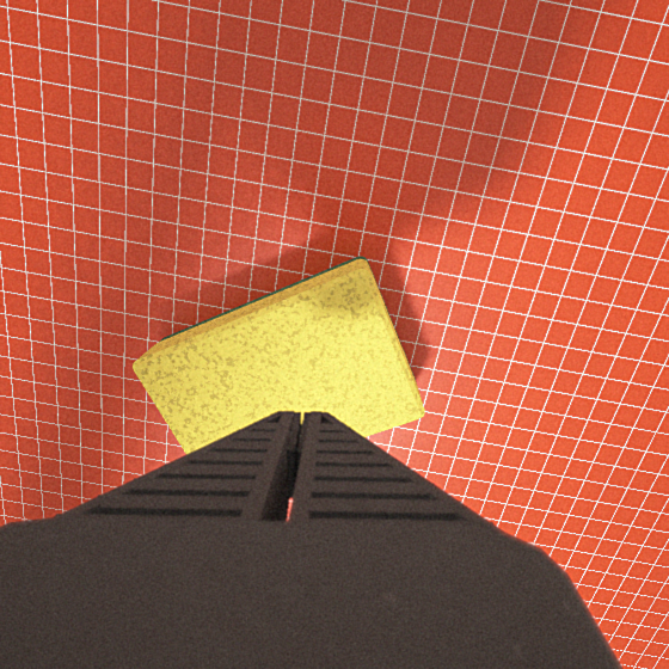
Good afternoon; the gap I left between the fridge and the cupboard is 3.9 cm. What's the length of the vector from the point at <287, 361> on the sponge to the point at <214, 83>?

11.1 cm

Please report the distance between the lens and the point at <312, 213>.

18.1 cm

